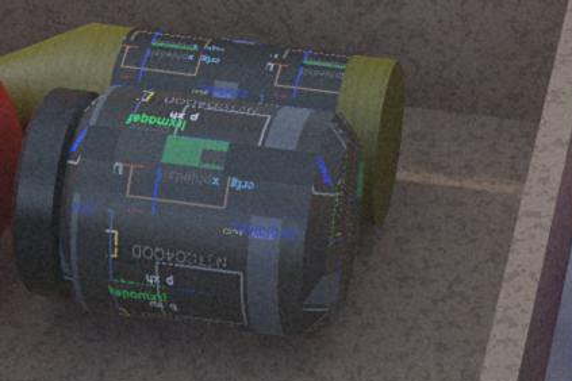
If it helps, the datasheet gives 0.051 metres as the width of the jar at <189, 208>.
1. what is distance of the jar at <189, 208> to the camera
~0.53 metres
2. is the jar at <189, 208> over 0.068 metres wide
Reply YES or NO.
NO
